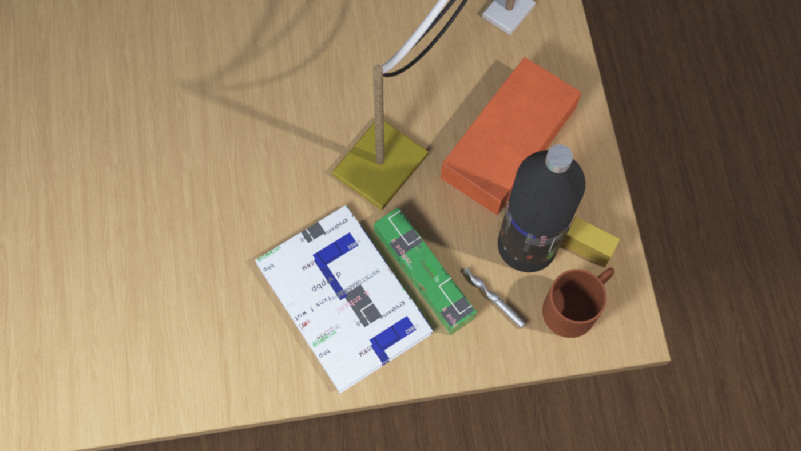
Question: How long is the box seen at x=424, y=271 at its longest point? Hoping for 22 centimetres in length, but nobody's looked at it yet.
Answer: I'd put the box seen at x=424, y=271 at 20 centimetres.

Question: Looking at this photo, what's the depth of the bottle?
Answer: The depth is 128 centimetres.

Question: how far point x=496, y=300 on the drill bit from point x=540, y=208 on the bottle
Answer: 24 centimetres

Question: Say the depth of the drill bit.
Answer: 147 centimetres, roughly.

